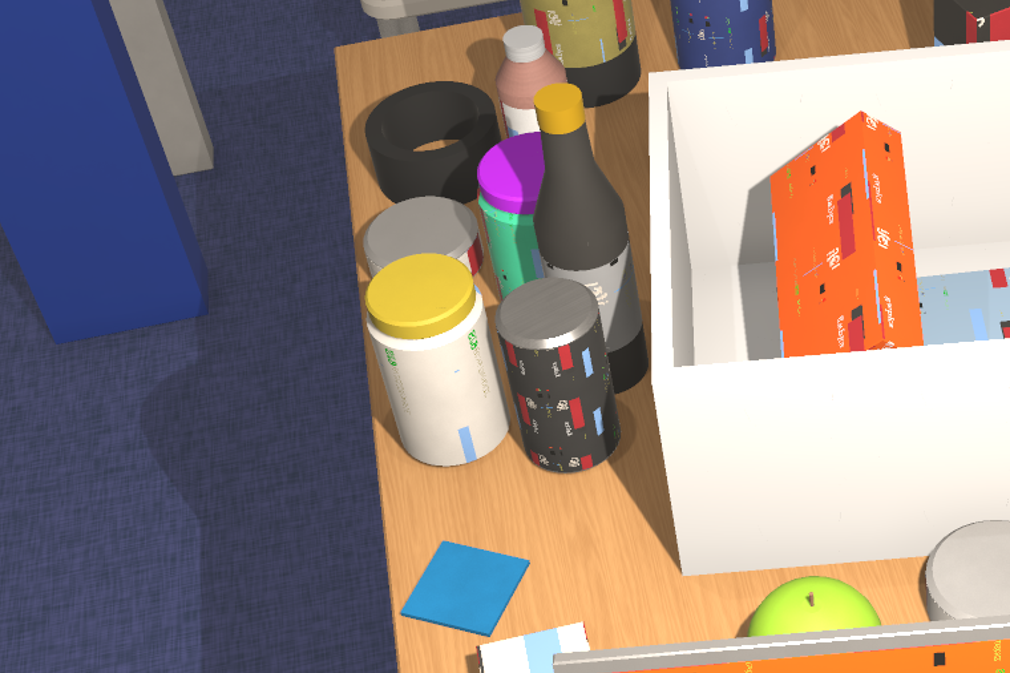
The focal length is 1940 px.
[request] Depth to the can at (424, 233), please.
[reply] ~4.7 ft
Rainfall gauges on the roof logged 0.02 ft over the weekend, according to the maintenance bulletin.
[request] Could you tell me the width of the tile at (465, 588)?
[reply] ~0.2 ft
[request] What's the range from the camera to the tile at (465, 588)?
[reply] ~4 ft
